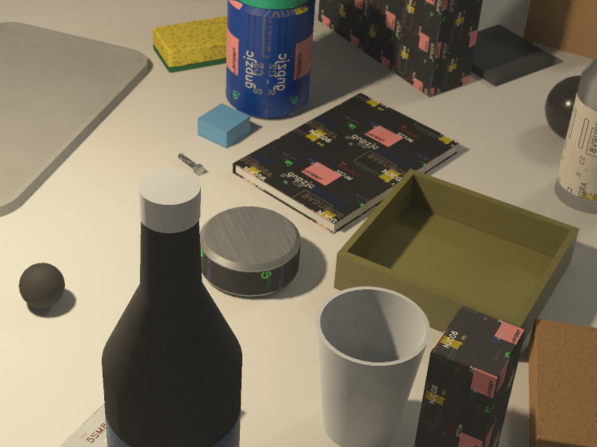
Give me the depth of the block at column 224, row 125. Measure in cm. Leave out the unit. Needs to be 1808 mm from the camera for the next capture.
108.7

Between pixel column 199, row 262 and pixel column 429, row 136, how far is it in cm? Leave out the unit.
58.4

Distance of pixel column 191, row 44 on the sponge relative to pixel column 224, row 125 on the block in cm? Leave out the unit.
15.2

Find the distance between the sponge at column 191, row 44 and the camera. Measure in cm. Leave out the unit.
119.5

